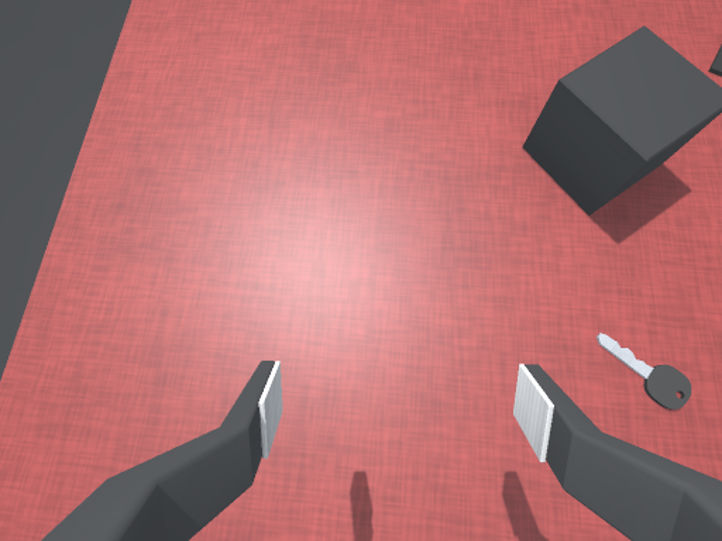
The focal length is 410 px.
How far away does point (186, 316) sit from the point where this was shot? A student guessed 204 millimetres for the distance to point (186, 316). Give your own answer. 235 millimetres.
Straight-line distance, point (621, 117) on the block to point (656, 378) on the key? 130 millimetres.
